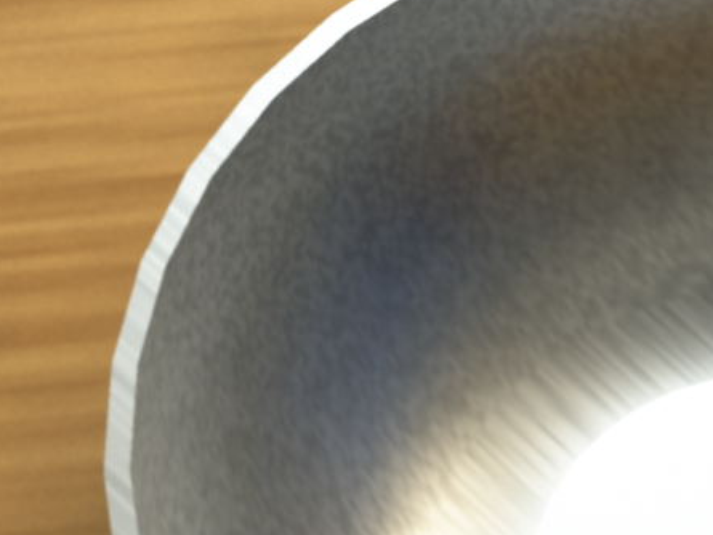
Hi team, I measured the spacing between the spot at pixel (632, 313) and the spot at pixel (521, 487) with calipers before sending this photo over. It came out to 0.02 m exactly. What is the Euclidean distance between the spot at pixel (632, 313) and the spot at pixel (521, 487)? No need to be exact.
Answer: 0.02 m
